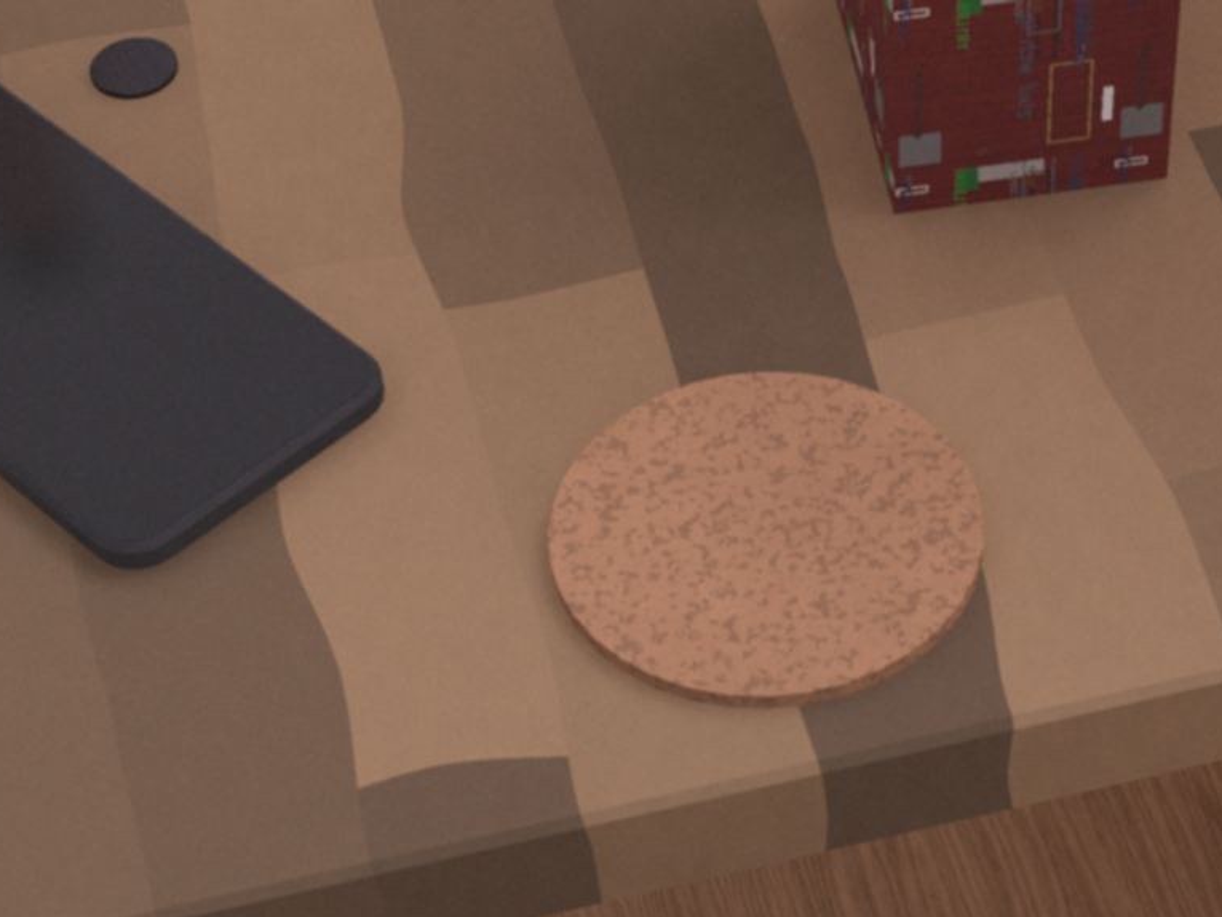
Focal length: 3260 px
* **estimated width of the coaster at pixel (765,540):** 9 cm
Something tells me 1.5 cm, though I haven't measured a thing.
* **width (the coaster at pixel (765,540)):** 9 cm
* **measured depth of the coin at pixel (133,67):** 78.5 cm
